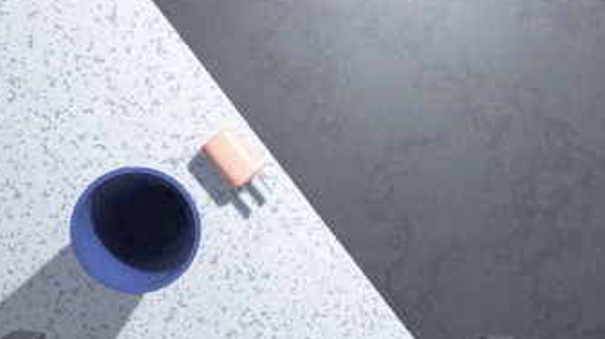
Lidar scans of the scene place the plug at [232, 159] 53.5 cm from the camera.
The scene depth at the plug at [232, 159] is 53.5 cm.
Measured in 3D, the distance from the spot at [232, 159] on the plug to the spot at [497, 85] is 25.4 cm.
